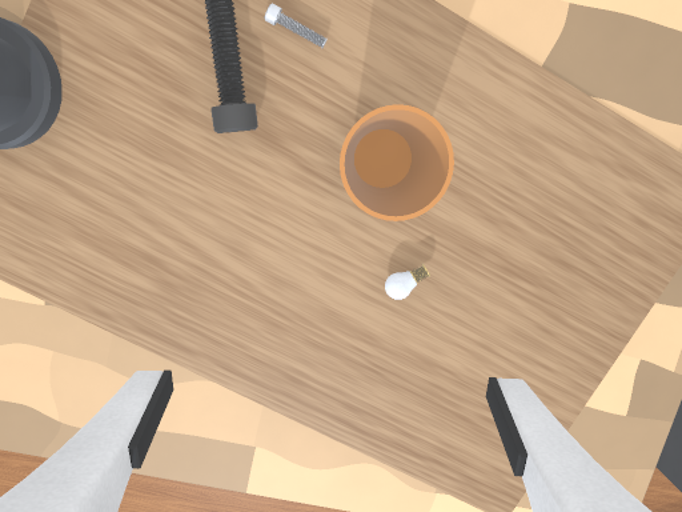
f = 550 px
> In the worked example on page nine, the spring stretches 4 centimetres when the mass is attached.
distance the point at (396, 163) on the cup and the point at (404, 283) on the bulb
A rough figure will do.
9 centimetres
